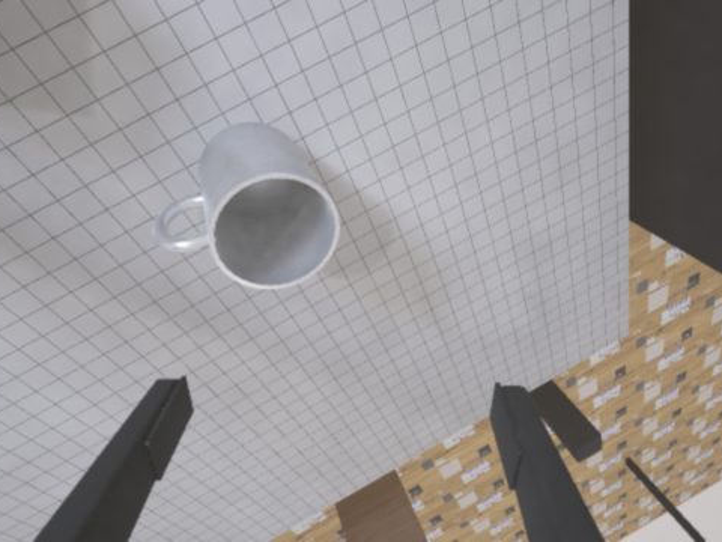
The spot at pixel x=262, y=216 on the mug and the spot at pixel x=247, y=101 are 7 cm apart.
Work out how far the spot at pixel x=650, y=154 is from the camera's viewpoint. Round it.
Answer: 56 cm
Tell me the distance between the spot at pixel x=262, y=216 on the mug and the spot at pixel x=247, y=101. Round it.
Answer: 7 cm
